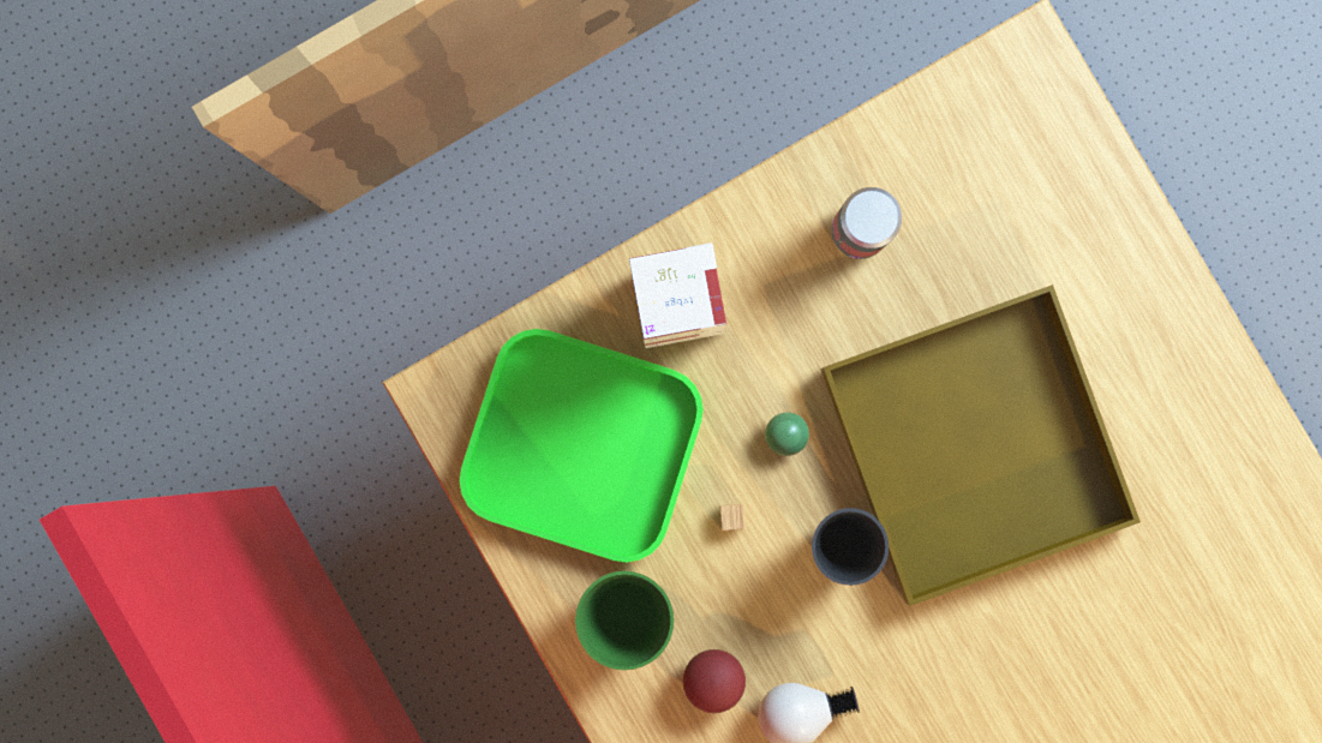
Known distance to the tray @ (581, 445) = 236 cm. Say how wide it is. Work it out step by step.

Distance = 236.0 cm (as stated)
Opposite edges: (479, 412), (683, 477)
Apparent size = sqrt((683 - 479)^2 + (477 - 412)^2) = 214 px
Focal length ≈ 2540 px
Physical size = distance * apparent size / focal length = 236.0 * 214 / 2540 = 19.9 cm
